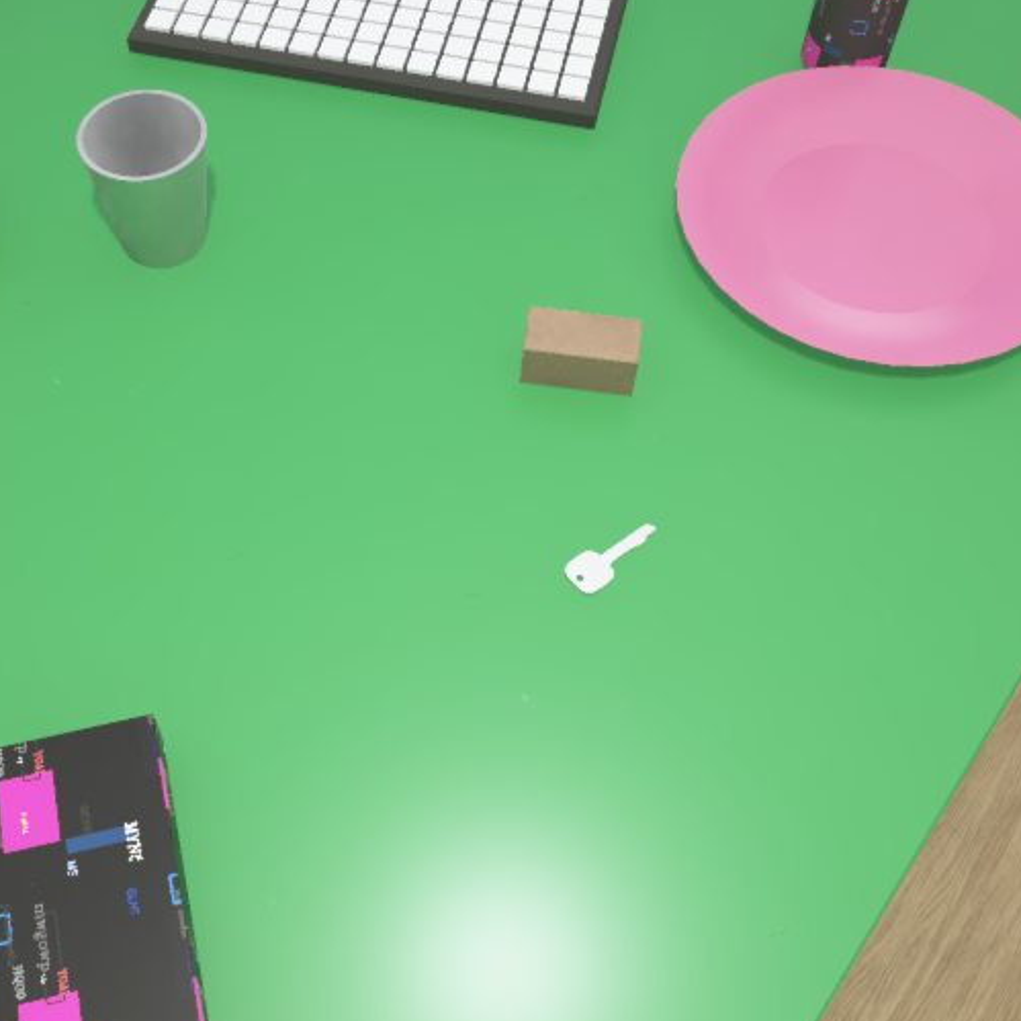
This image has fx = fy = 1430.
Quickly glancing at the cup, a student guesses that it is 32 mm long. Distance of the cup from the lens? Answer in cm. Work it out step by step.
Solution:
Physical span ≈ 9.4 cm
Endpoints: (141, 91), (141, 264)
Apparent span = 264 - 91 = 173 px
Distance from the camera = focal length * physical span / apparent span = 1430 * 9.4 / 173 = 77.7 cm
